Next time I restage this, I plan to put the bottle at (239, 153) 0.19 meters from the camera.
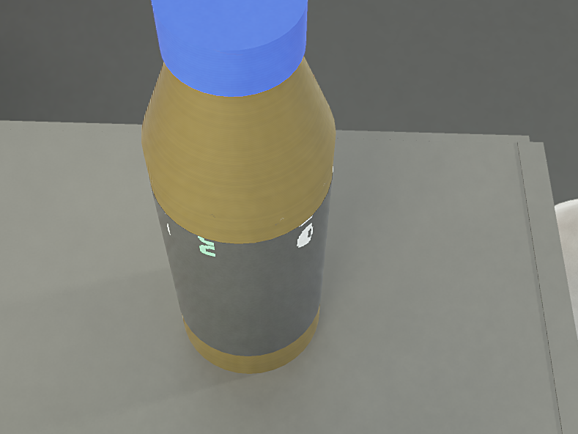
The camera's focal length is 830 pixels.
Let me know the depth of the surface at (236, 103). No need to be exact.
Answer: 0.17 meters
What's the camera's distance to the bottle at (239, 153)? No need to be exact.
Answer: 0.18 meters
